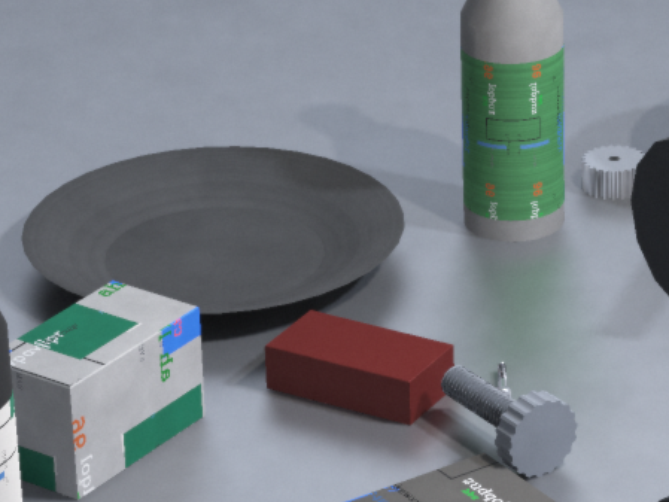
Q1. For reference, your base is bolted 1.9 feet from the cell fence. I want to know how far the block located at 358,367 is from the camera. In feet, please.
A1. 7.2

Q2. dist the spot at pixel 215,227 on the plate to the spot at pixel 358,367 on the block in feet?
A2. 0.9

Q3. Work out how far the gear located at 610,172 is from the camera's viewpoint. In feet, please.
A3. 8

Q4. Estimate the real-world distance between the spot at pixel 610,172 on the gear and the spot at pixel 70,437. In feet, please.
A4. 1.6

